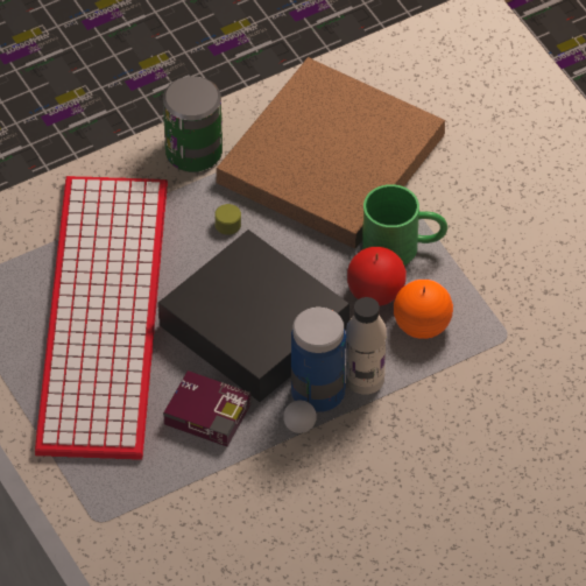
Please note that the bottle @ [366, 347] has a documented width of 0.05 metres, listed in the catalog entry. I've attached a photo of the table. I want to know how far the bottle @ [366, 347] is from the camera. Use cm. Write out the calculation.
Real size ≈ 5.0 cm (as stated)
Edges: (346, 346), (385, 346)
Size in the image = 385 − 346 = 39 px
Focal length ≈ 3490 px
Distance = focal length × real size / size in the image = 3490 × 5.0 / 39 = 447.4 cm
